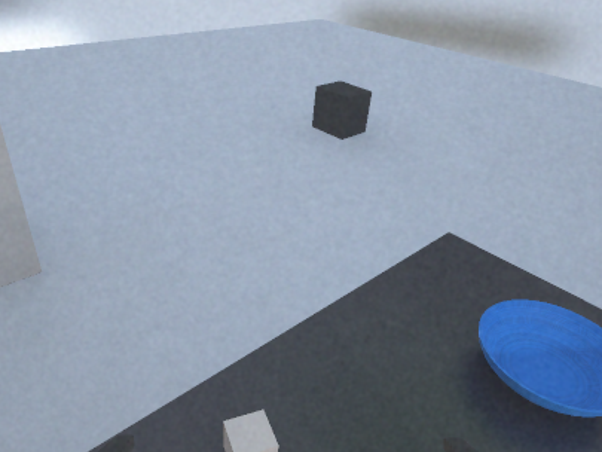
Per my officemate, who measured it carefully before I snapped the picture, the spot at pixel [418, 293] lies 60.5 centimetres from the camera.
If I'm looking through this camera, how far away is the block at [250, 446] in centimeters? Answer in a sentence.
Relative to the camera, the block at [250, 446] sits at a depth of 36.8 centimeters.
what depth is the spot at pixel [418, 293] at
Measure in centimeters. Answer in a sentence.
Along the camera's viewing axis, the spot at pixel [418, 293] is 60.5 centimeters out.
